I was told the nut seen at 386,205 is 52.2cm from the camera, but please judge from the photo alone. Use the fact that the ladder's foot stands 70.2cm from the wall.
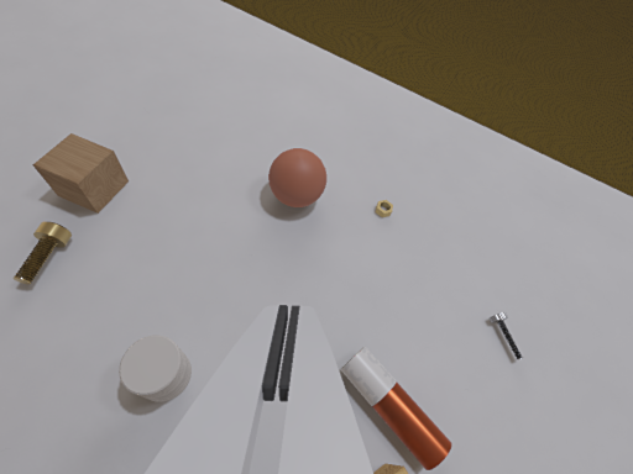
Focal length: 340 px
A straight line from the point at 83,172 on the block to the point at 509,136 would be 161cm long.
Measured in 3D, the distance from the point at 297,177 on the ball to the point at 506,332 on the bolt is 18.4cm.
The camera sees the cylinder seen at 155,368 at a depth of 17.6cm.
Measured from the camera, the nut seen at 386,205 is 29.2cm away.
